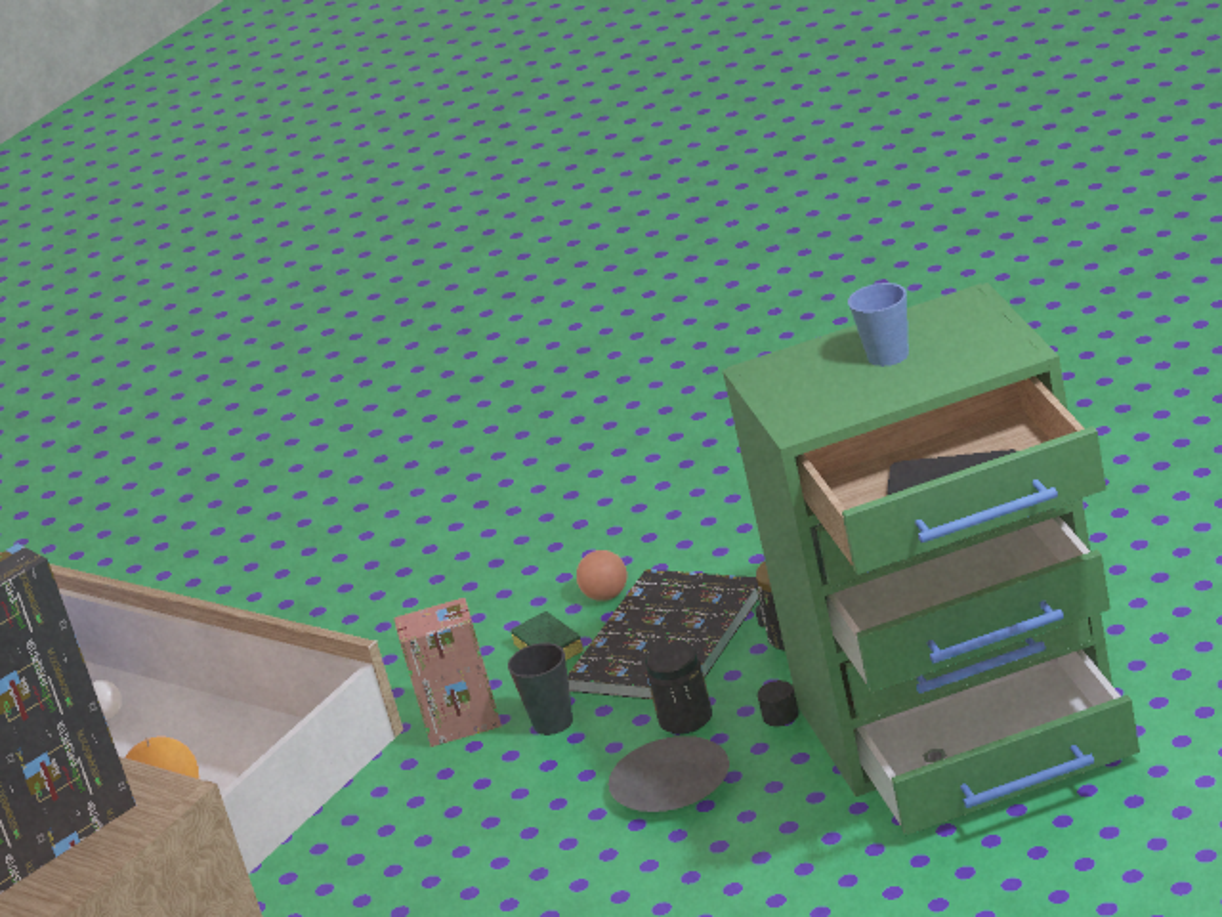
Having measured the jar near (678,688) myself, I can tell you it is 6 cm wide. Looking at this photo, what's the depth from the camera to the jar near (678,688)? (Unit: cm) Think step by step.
Physical span = 6.0 cm (from the question)
Edge pixels: (651, 694), (703, 682)
Apparent span = sqrt((703 - 651)^2 + (694 - 682)^2) = 53 px
Focal length ≈ 3110 px
Distance = focal length * physical span / apparent span = 3110 * 6.0 / 53 = 352.1 cm
